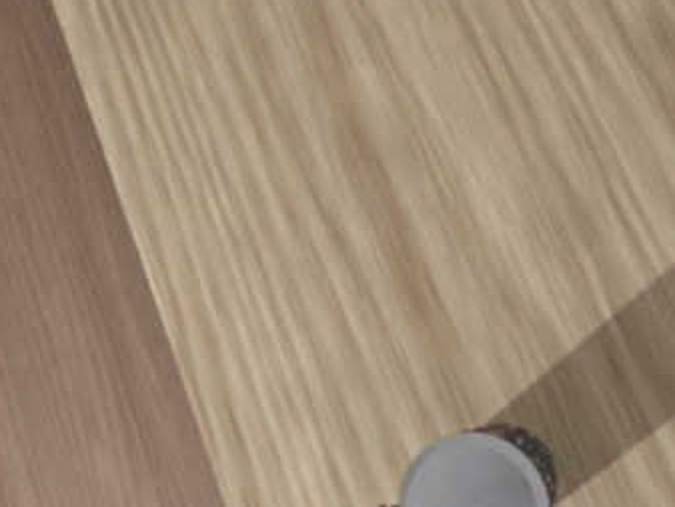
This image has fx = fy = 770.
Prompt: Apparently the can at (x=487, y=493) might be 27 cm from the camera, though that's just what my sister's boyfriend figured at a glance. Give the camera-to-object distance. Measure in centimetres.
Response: 25

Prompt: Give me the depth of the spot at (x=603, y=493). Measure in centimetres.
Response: 36

